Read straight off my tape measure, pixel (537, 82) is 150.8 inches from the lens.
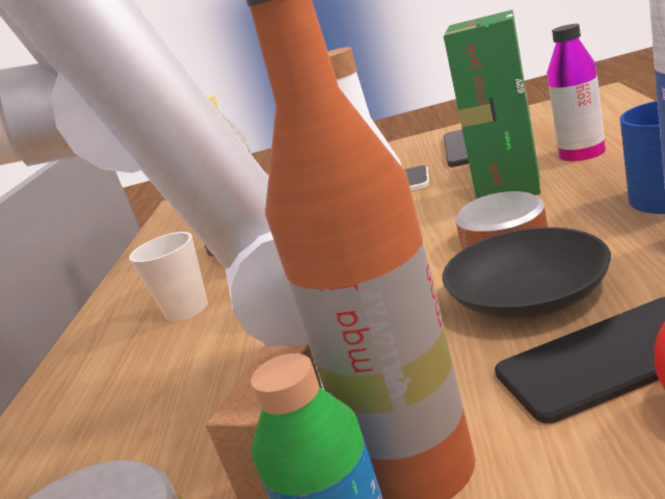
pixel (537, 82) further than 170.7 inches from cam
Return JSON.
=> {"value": false}
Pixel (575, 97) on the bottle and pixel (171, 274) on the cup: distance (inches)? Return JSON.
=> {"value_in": 15.8}
